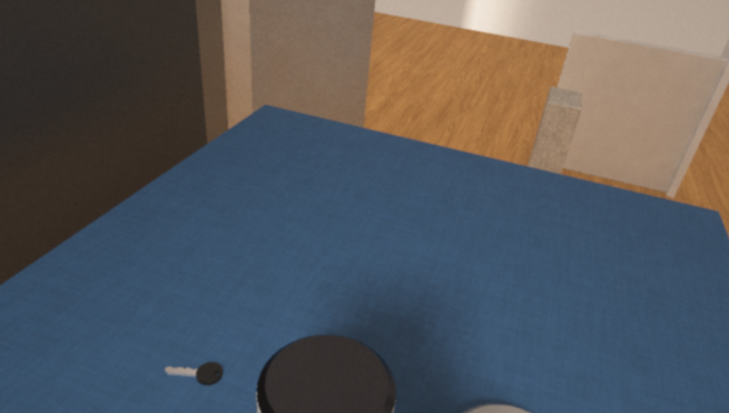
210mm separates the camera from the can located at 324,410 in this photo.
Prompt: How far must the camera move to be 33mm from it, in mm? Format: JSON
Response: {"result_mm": 177}

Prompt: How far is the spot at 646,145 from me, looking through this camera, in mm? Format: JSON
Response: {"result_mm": 1984}

